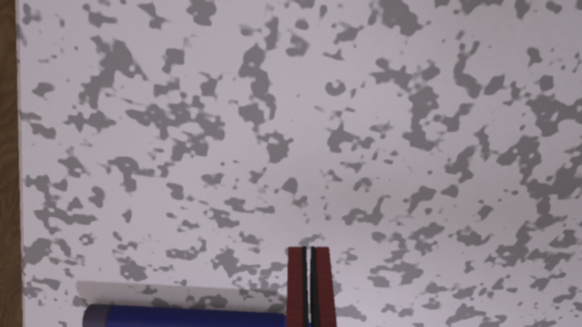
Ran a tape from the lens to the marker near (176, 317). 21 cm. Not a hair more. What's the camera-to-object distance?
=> 21 cm
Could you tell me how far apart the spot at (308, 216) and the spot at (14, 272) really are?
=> 73 cm
